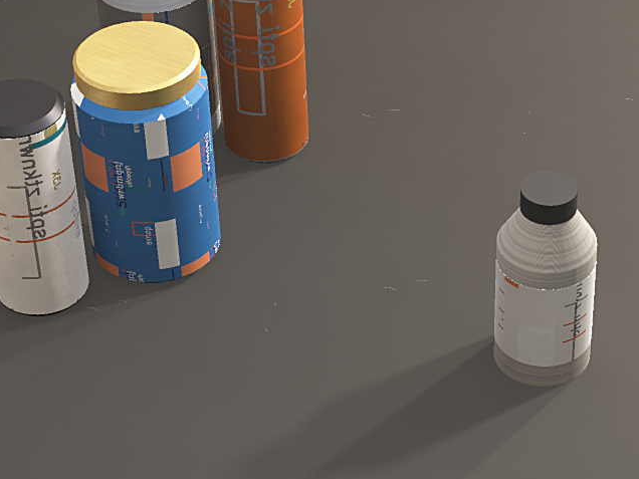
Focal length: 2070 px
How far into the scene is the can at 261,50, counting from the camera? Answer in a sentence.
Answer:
I'd say 48.9 inches.
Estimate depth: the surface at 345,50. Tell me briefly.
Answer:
Estimated at 55 inches.
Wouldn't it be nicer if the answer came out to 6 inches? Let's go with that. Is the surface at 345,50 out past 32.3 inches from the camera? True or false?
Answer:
true
